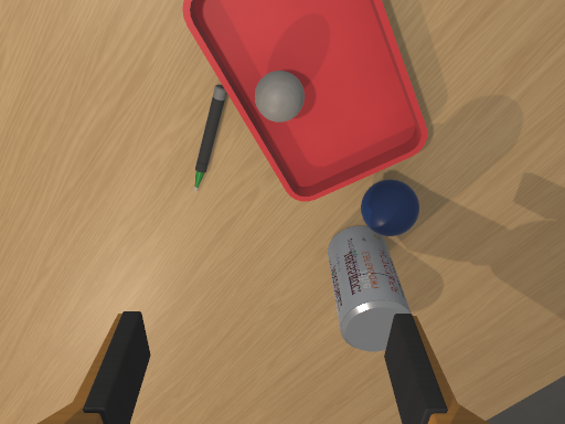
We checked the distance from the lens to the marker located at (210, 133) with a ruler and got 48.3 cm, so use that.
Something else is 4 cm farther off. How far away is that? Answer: 52.3 cm
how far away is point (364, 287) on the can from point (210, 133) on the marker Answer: 24.9 cm
